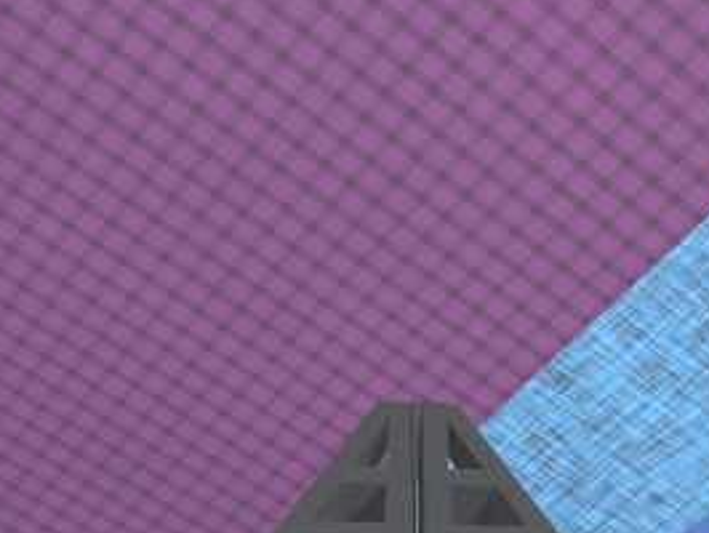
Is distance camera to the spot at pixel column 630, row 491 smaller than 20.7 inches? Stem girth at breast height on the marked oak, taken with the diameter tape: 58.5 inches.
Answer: yes
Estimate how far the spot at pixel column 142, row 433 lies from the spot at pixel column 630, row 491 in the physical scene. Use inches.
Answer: 5.6 inches
